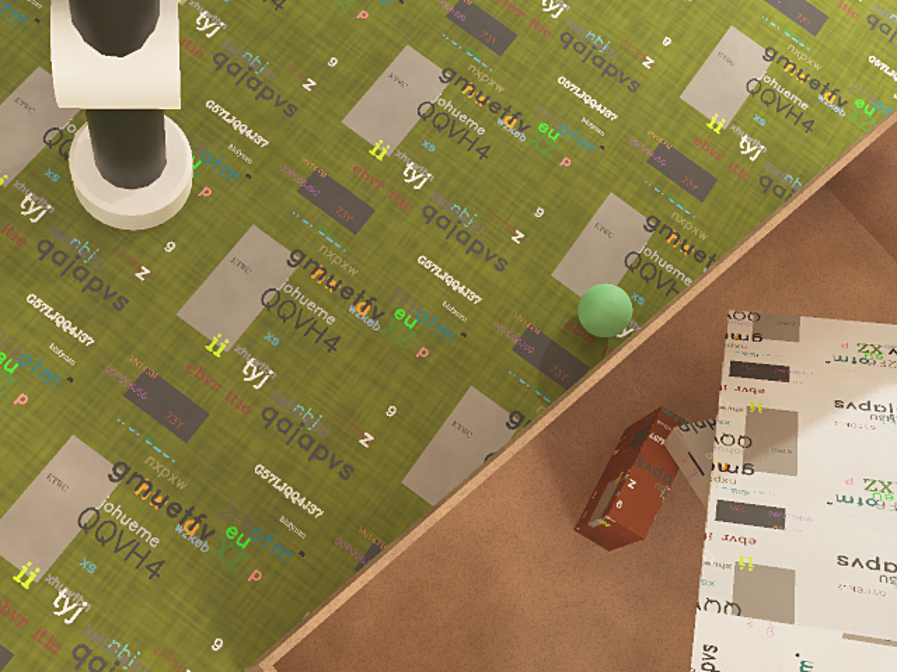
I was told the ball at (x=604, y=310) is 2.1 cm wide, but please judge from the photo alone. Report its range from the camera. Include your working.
Real span ~ 3.8 cm
Opposite edges: (578, 310), (631, 310)
Span in the image = 631 - 578 = 53 px
Focal length ~ 1160 px
Distance = focal length * real span / span in the image = 1160 * 3.8 / 53 = 83.2 cm
